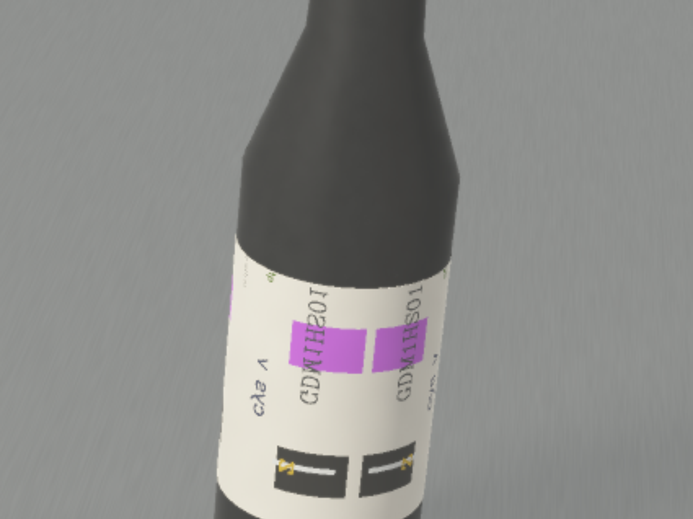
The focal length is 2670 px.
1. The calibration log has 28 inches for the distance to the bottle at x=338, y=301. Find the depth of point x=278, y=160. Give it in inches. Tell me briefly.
That's 27.9 inches.
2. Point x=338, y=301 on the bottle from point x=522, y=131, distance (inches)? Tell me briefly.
I get 17.9 inches.
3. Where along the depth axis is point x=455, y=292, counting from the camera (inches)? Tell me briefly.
The depth is 39.1 inches.
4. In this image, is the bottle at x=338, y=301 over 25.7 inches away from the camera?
yes
